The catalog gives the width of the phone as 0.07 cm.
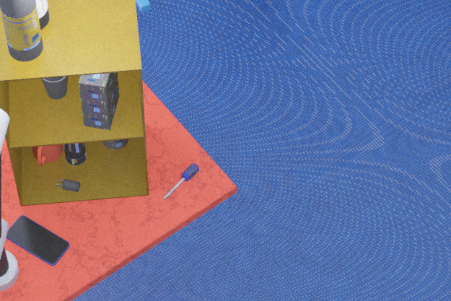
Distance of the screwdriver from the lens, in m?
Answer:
about 3.15 m
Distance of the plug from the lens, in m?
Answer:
about 3.14 m
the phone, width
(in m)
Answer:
It looks closer to 0.07 m, so I'd double-check that 0.07 cm.
